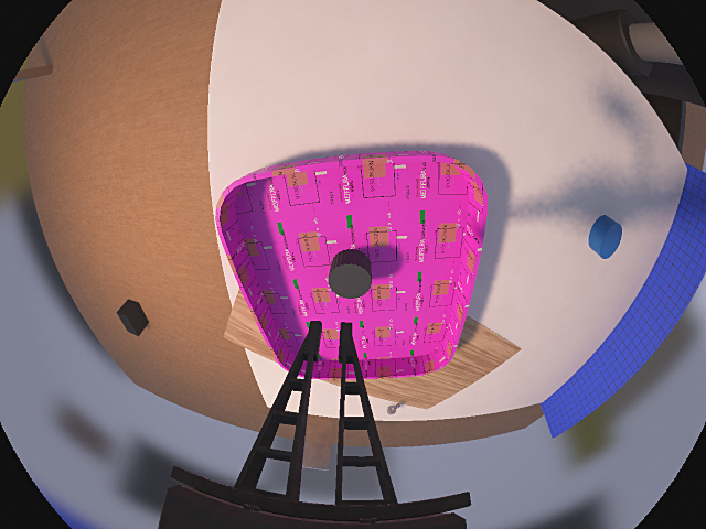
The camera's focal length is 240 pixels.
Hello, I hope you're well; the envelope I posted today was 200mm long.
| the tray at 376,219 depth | 207mm |
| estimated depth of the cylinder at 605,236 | 172mm |
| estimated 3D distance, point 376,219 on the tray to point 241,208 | 126mm |
